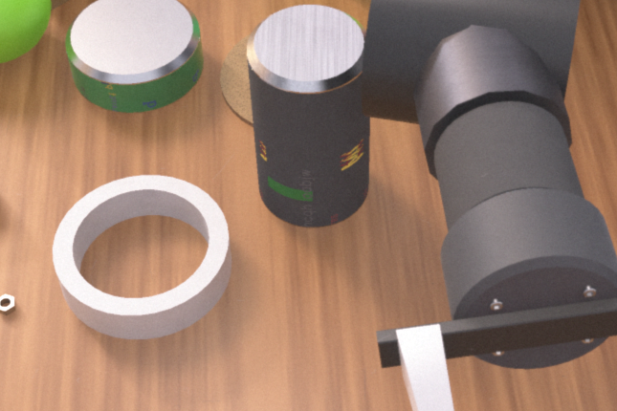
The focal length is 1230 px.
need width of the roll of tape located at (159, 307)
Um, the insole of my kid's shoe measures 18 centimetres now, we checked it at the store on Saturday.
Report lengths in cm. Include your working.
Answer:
Depth ≈ 67.8 cm
Endpoints: (58, 278), (228, 236)
Size in pixels = √((228 - 58)² + (278 - 236)²) = 175 px
Actual size = depth · size in pixels / focal length = 67.8 · 175 / 1230 = 9.6 cm
